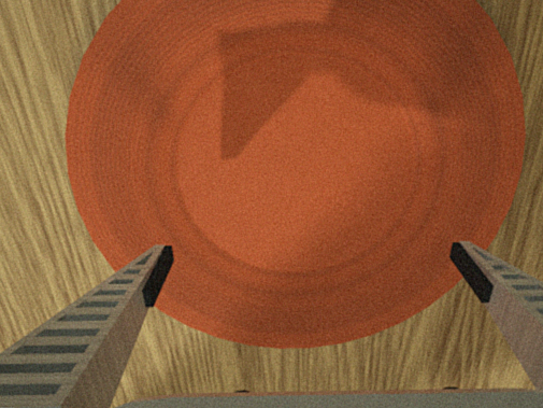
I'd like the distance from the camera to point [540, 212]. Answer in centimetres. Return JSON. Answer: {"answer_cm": 17}
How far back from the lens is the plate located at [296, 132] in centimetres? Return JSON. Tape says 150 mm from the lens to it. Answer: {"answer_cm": 15}
